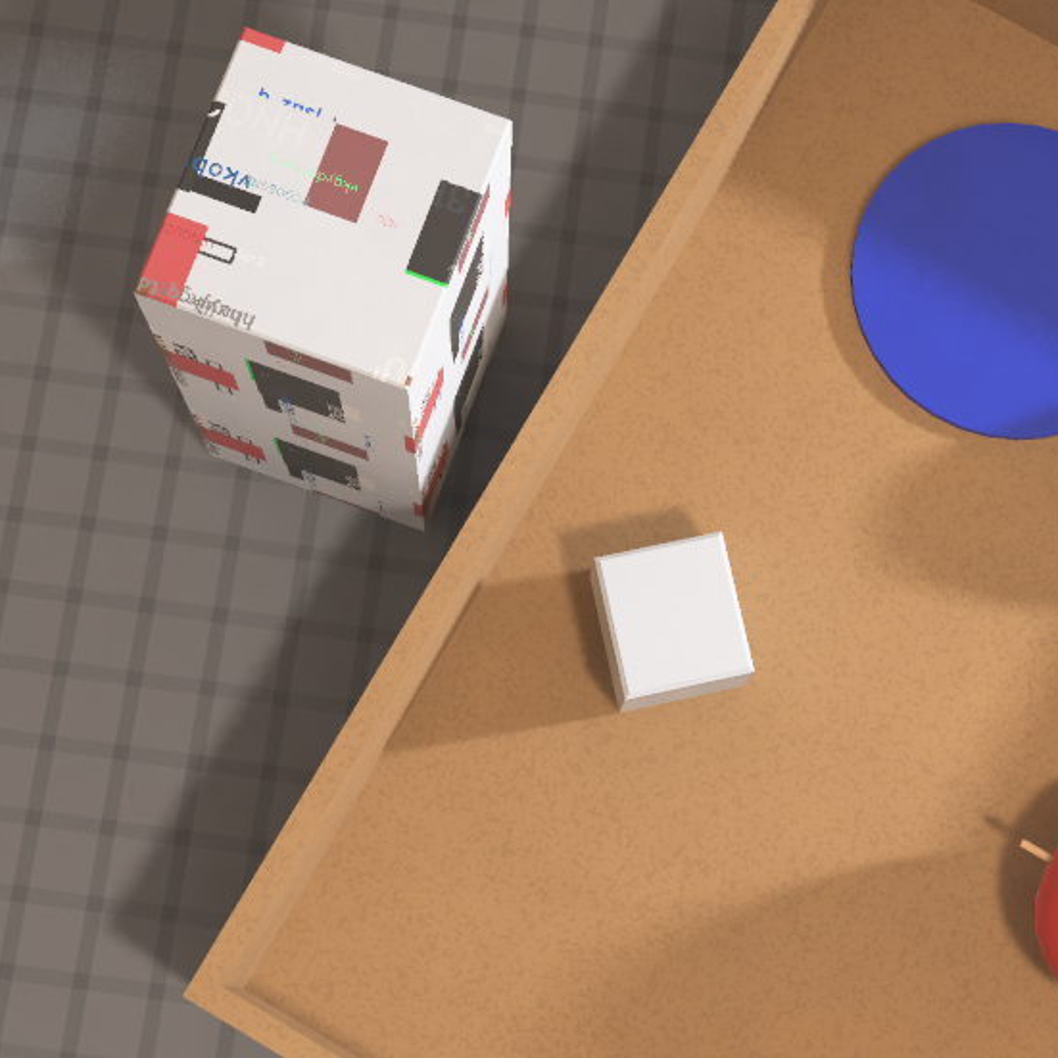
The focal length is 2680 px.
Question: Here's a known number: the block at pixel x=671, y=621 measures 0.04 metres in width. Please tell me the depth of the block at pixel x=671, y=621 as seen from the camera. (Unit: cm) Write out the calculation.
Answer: True size = 4.0 cm (given)
Edge pixels: (604, 636), (737, 606)
Size in pixels = √((737 − 604)² + (636 − 606)²) = 136 px
Distance = focal length × true size / size in pixels = 2680 × 4.0 / 136 = 78.8 cm
